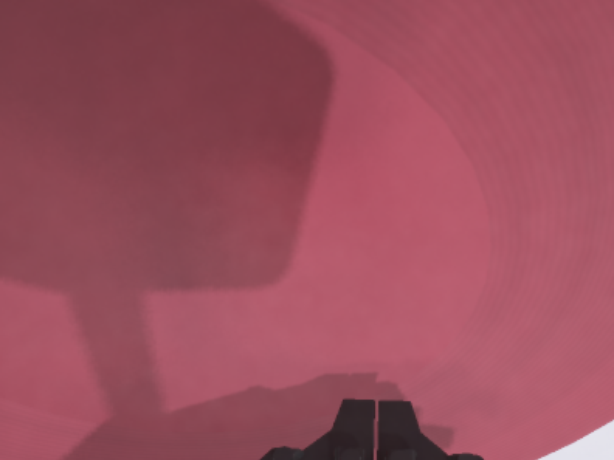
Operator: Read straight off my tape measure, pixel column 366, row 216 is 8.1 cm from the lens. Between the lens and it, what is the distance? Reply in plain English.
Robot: The answer is 8.1 cm.
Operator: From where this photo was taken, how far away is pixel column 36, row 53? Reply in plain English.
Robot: 6.3 cm.
